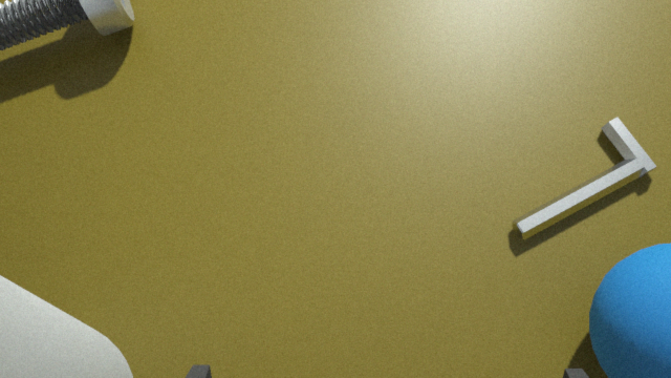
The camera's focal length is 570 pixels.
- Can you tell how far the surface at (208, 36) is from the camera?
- 22.5 cm
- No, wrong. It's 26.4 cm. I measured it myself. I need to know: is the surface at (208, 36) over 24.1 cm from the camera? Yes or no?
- Yes
